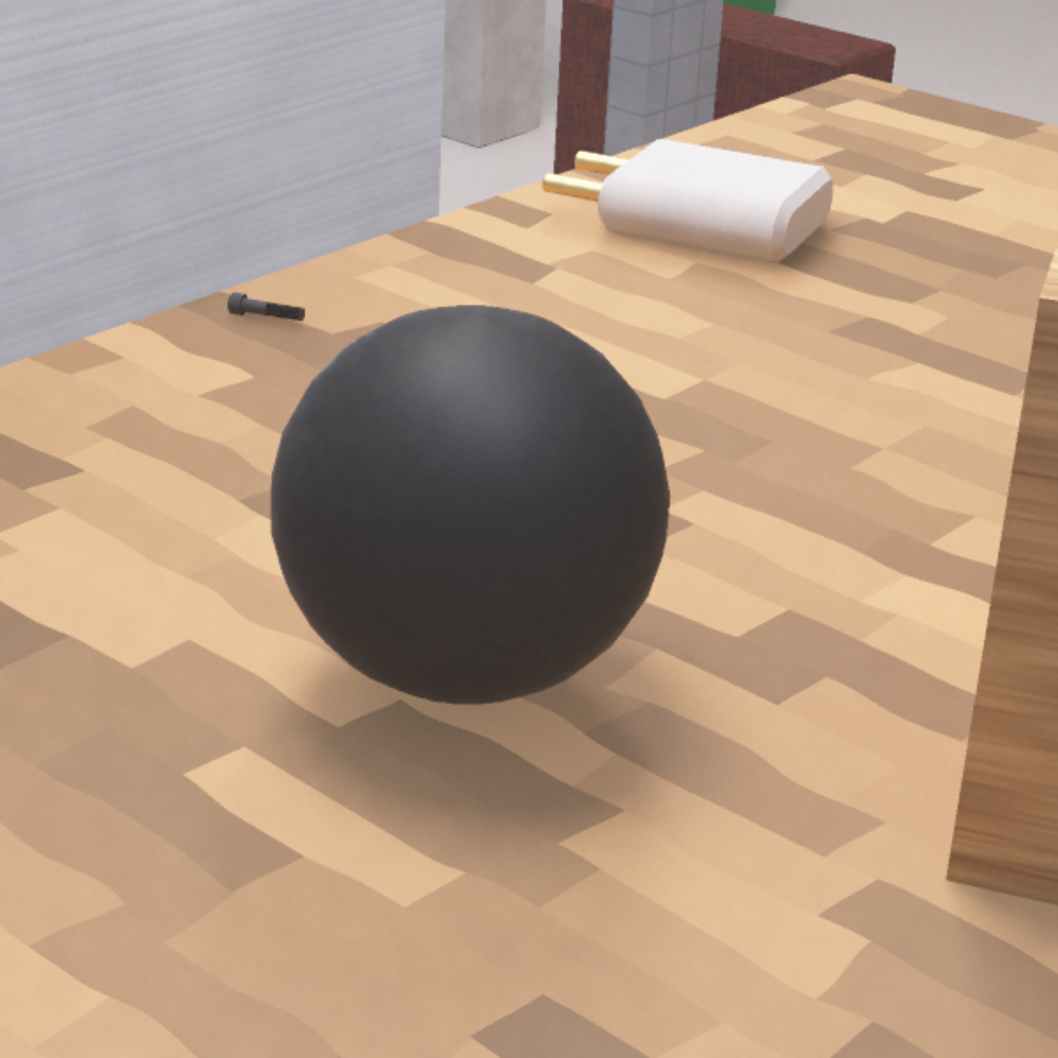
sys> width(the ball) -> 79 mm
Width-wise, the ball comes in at 79 mm.
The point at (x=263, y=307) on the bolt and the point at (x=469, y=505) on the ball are 243 mm apart.
